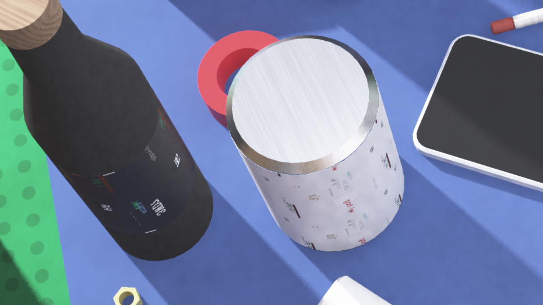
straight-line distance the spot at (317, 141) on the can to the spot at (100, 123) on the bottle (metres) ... 0.102
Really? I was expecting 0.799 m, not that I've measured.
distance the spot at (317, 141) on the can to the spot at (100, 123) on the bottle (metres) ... 0.102
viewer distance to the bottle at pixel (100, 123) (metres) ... 0.679
